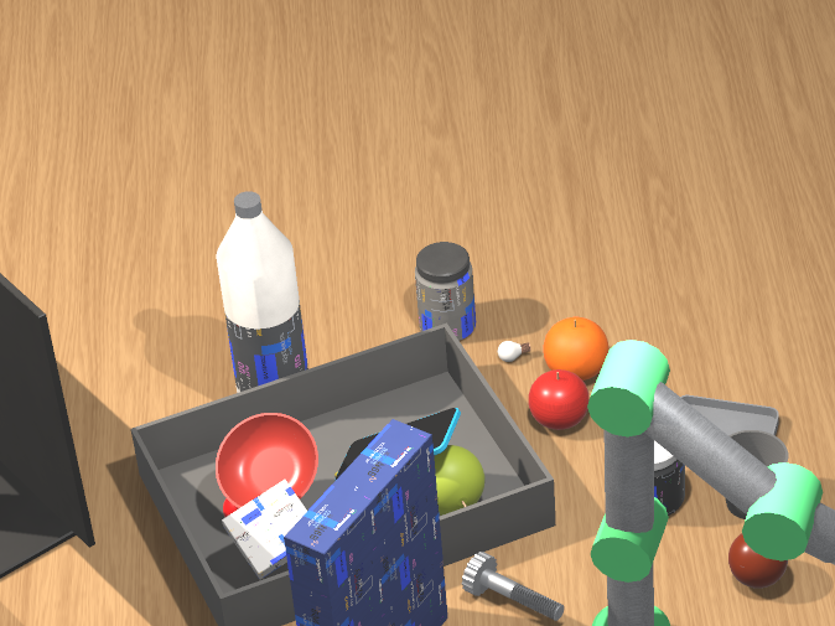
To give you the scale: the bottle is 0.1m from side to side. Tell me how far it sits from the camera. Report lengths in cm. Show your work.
Real span = 10.0 cm (as stated)
Edges: (222, 295), (296, 283)
Apparent span = √((296 - 222)² + (295 - 283)²) = 75 px
Focal length ≈ 2640 px
Distance = focal length · real span / apparent span = 2640 · 10.0 / 75 = 352.0 cm
